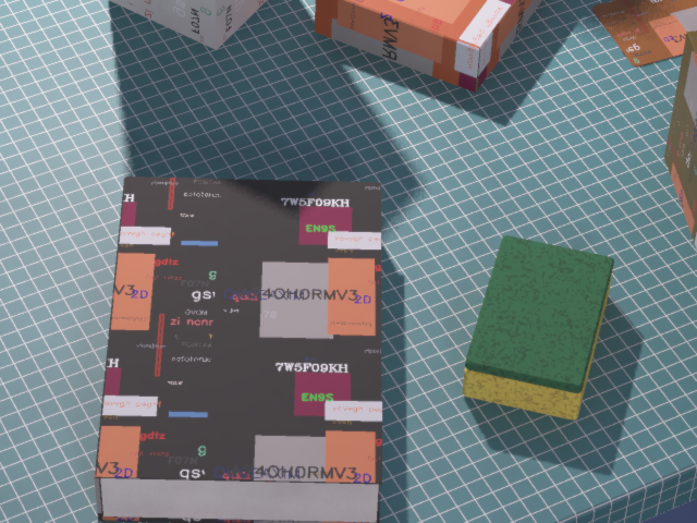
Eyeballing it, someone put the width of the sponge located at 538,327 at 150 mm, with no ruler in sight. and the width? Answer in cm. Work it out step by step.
Distance from the camera: about 112.7 cm
Opposite edges: (481, 312), (596, 341)
Apparent size = sqrt((596 - 481)^2 + (341 - 312)^2) = 119 px
Focal length: about 2330 px
Actual size = distance from the camera * apparent size / focal length = 112.7 * 119 / 2330 = 5.8 cm
